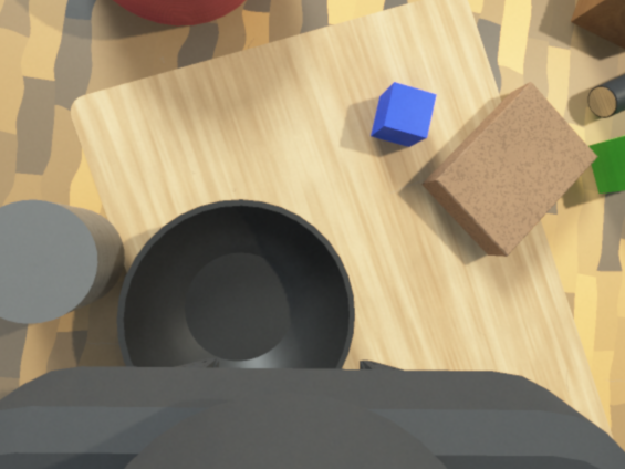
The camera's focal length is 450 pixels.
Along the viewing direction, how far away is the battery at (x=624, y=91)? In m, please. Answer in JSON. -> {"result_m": 0.271}
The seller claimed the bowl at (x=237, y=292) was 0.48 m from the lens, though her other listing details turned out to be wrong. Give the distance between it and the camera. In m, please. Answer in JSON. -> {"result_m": 0.248}
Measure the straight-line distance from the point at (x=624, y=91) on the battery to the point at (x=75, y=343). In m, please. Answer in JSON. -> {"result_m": 0.348}
